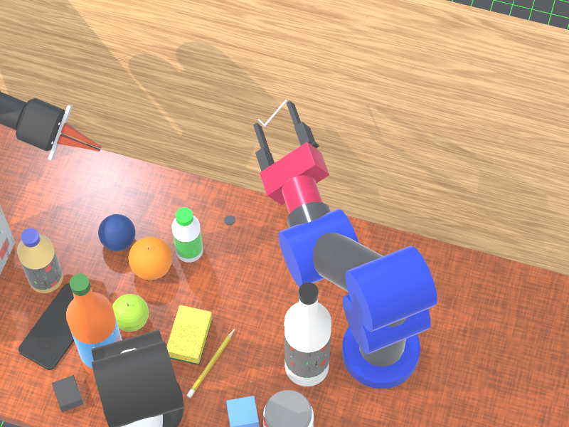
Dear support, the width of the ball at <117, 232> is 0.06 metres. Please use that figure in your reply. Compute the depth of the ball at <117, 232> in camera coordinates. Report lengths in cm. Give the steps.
True size ≈ 6.0 cm (given)
Opposite edges: (98, 232), (134, 232)
Apparent size = 134 − 98 = 36 px
Focal length ≈ 1310 px
Distance = focal length × true size ÷ apparent size = 1310 × 6.0 ÷ 36 = 218.3 cm
